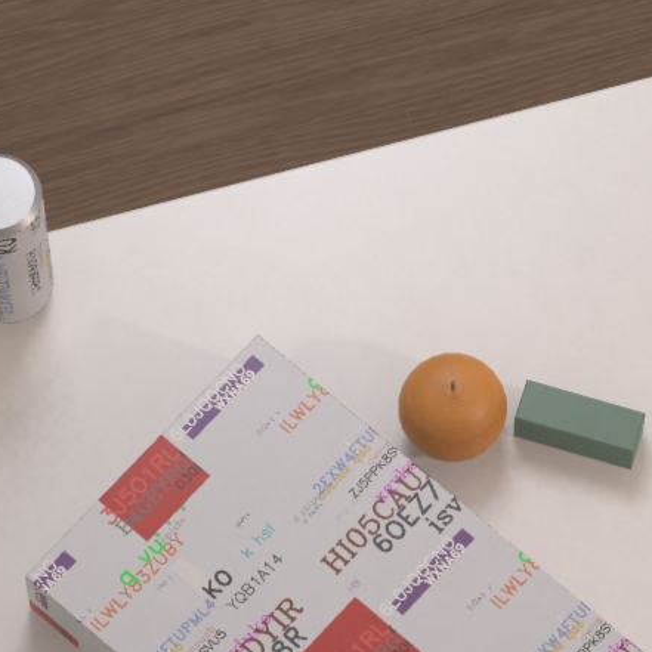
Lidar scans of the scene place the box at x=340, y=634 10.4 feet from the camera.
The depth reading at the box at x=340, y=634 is 10.4 feet.
